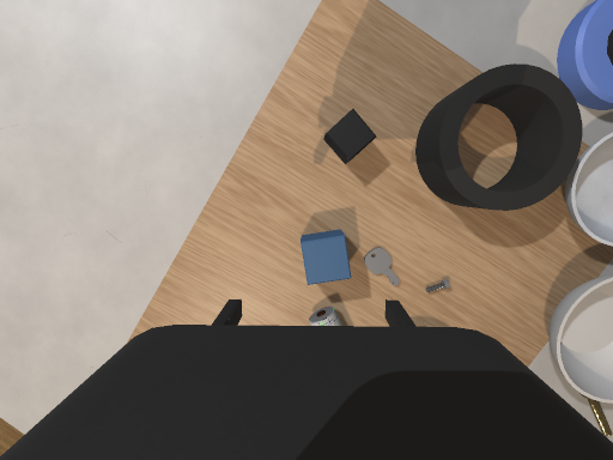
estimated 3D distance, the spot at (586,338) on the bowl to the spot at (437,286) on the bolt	0.154 m
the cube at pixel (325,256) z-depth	0.239 m
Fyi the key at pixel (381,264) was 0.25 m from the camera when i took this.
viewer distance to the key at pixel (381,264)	0.25 m
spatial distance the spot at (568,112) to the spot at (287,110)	0.191 m
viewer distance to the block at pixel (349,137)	0.213 m
